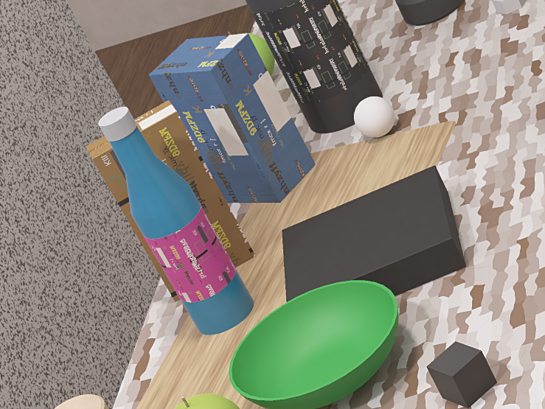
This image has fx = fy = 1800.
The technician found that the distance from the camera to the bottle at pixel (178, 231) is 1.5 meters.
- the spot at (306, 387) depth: 1.41 meters
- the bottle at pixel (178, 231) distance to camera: 1.5 meters
